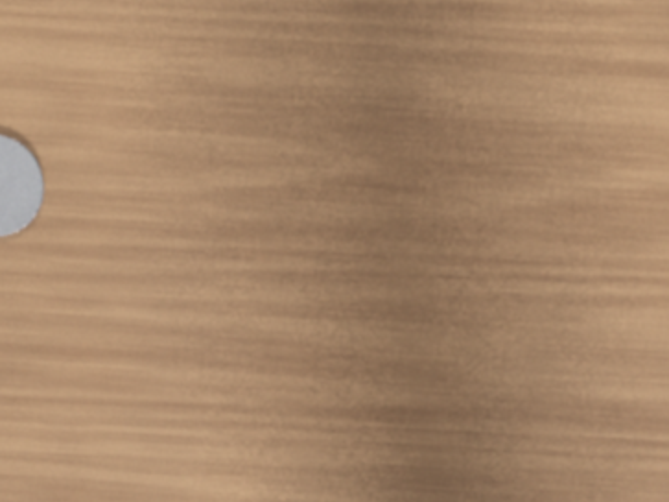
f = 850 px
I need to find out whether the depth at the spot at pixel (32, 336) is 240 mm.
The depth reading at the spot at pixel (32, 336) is 185 mm.
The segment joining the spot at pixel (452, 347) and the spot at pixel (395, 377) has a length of 14 mm.
